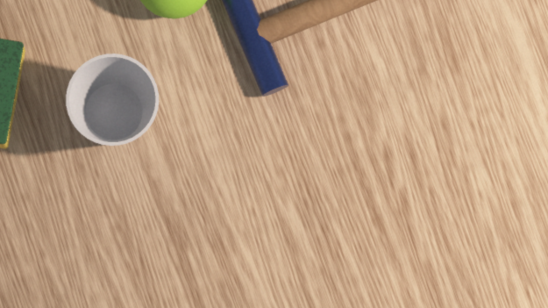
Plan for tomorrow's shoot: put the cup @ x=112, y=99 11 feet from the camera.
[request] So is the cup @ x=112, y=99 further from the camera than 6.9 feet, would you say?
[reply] yes
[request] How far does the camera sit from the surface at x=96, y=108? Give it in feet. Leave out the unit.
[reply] 9.1
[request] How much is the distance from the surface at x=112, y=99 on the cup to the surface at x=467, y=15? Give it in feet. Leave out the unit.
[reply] 1.1
